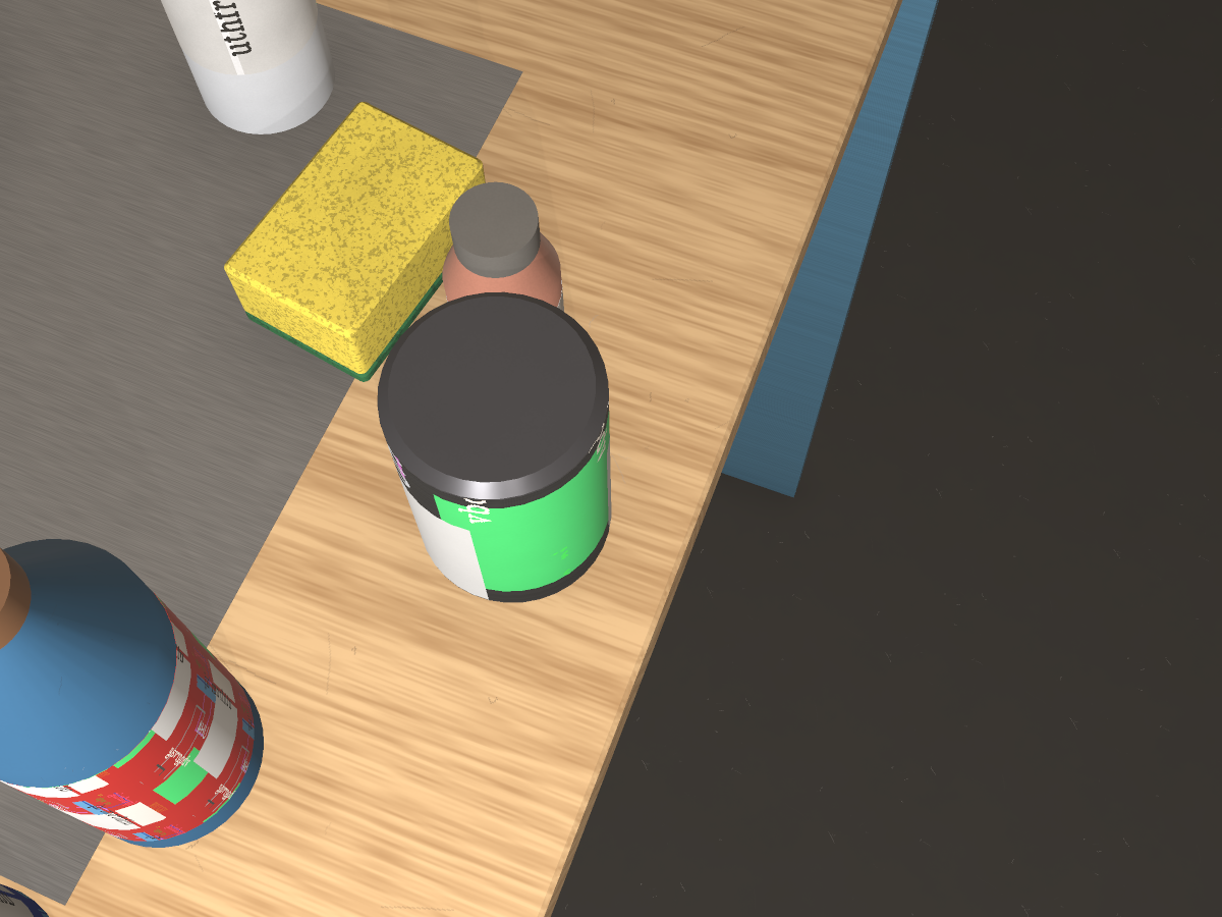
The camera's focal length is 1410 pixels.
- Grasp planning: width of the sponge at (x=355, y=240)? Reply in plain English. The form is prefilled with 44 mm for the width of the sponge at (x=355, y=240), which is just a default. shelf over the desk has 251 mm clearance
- Width-wise, the sponge at (x=355, y=240) comes in at 70 mm.
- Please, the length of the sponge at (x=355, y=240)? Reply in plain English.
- Along its longest axis, the sponge at (x=355, y=240) measures 101 mm.
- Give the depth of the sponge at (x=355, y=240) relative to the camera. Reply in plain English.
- The distance from the camera to the sponge at (x=355, y=240) is 551 mm.
